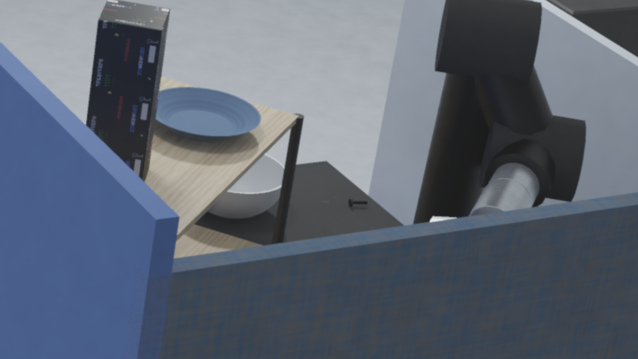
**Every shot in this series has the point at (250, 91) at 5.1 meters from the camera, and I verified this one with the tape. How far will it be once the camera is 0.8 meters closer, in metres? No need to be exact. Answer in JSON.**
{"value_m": 4.3}

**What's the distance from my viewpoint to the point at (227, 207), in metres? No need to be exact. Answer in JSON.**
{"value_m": 2.8}

